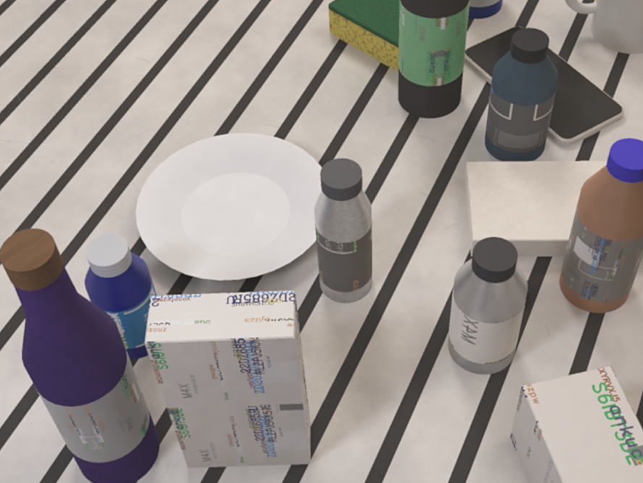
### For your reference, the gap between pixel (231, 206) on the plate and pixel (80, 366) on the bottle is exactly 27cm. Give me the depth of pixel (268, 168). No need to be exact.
~77cm

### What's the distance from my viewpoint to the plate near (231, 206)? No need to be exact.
~75cm

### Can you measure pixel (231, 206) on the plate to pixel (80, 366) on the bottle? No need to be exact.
27cm

